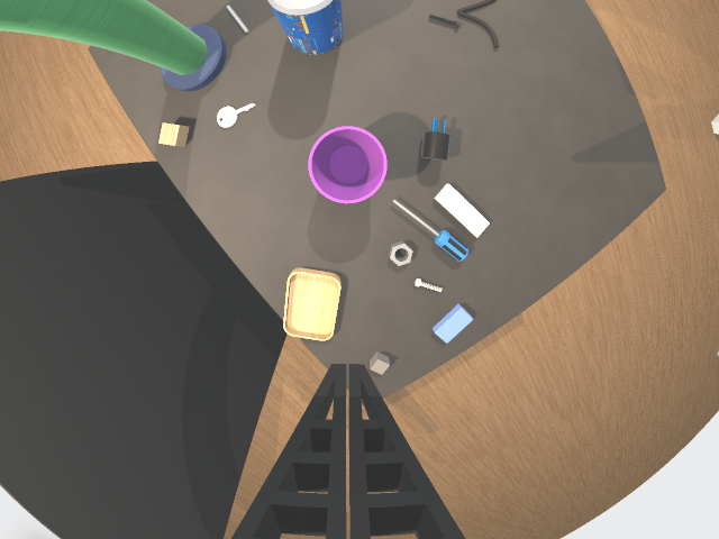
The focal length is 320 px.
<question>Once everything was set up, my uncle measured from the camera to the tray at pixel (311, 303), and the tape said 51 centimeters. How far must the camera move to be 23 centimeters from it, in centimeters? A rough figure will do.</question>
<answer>28 centimeters</answer>
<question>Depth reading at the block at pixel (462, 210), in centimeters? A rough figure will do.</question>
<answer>45 centimeters</answer>
